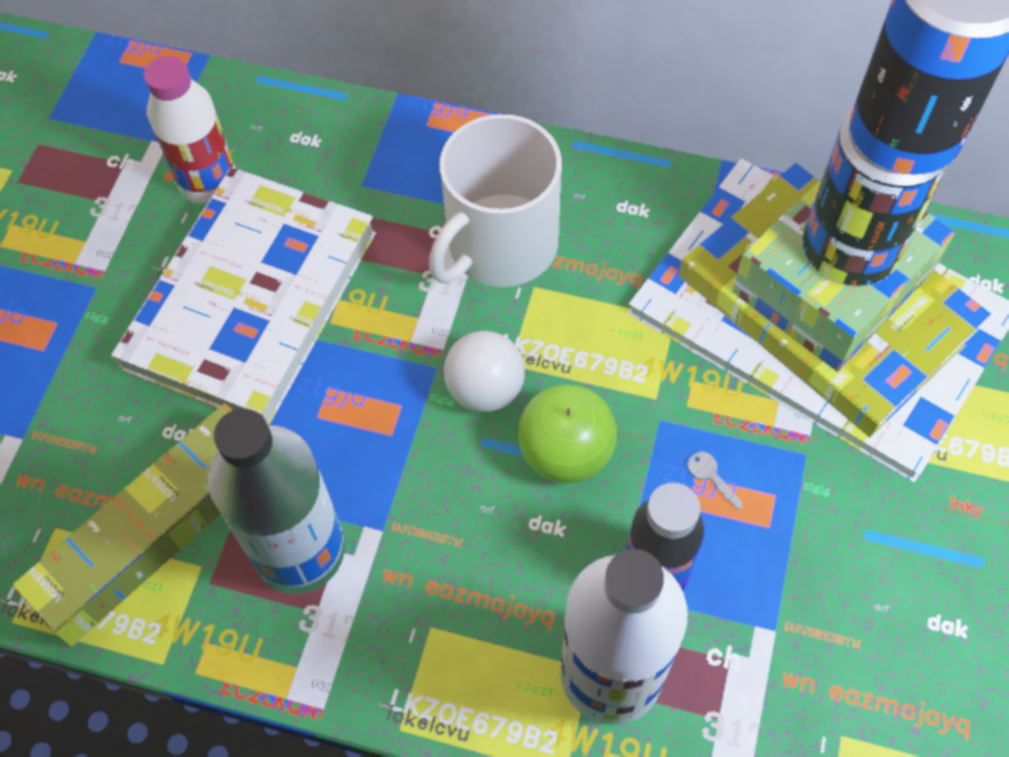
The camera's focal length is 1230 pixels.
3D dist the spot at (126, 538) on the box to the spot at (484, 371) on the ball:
260 millimeters
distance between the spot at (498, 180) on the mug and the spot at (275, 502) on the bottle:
357 millimeters
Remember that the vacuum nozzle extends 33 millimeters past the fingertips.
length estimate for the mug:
124 millimeters
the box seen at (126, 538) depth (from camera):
807 millimeters
